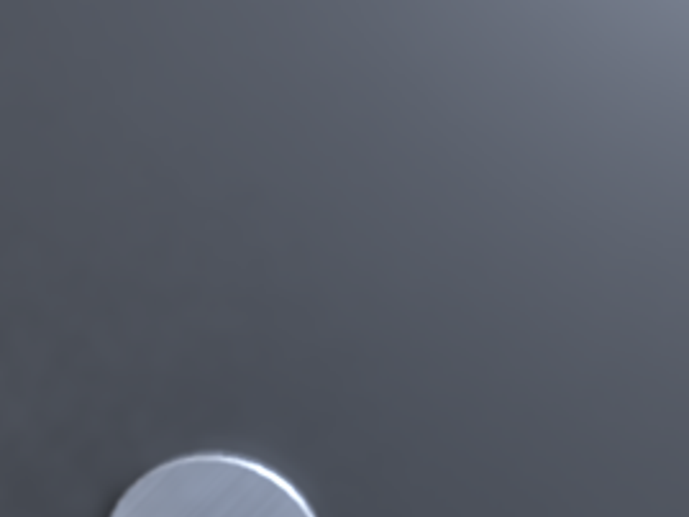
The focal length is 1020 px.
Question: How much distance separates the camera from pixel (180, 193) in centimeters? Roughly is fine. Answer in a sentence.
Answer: I'd say 9 centimeters.

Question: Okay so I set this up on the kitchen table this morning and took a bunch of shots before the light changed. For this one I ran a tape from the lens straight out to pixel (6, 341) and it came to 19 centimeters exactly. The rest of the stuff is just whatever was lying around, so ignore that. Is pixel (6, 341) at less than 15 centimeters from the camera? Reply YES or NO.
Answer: NO.

